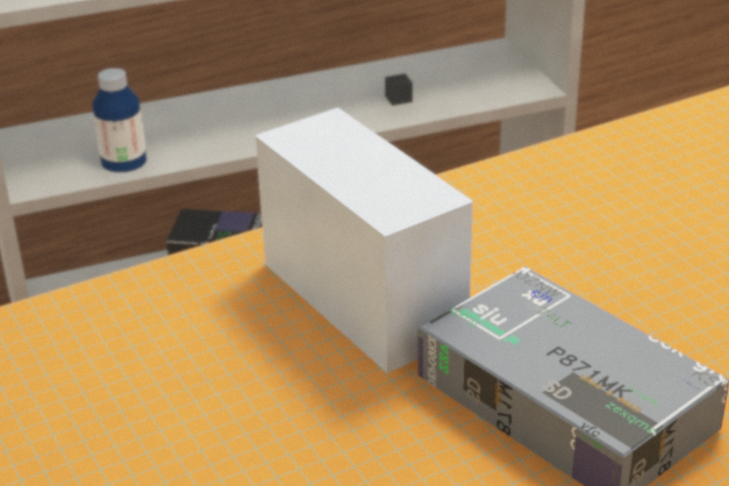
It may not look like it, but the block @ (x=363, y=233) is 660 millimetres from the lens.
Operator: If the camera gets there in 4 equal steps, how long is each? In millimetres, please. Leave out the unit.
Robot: 165
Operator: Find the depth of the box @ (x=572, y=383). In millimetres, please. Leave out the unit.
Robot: 628
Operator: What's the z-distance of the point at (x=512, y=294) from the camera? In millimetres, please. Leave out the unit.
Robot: 688
